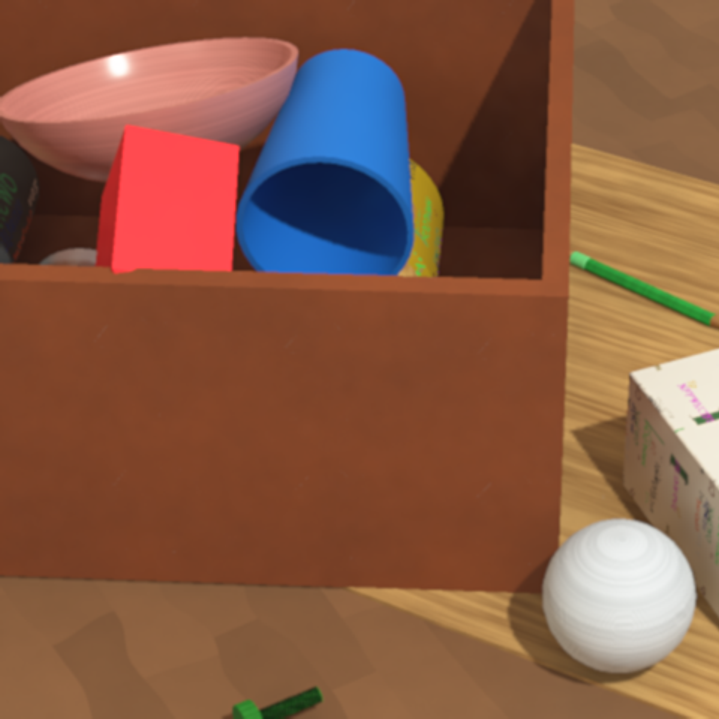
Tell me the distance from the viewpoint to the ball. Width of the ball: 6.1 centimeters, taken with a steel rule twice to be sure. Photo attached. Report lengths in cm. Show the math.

Physical size ≈ 6.1 cm (your figure)
Opposite edges: (544, 596), (694, 596)
Apparent size = 694 - 544 = 150 px
Focal length ≈ 2210 px
Depth = focal length * physical size / apparent size = 2210 * 6.1 / 150 = 89.9 cm
